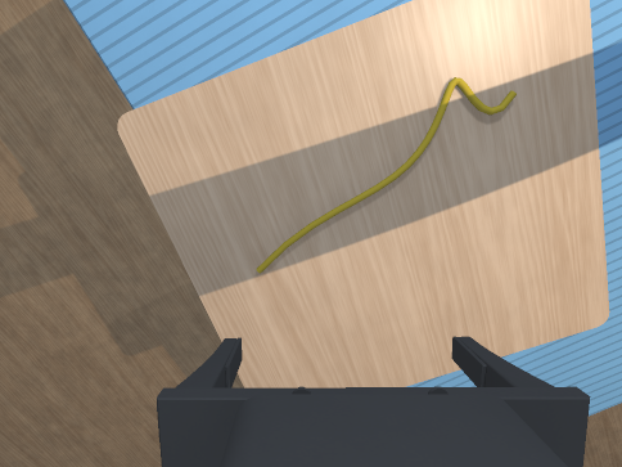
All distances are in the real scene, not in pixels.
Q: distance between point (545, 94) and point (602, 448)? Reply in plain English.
Around 197.1cm, point to point.
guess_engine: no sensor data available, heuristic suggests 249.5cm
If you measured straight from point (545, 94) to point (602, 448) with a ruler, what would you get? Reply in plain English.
About 197.1cm, straight-line.
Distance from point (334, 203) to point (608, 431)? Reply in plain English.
My estimate is 196.4cm.
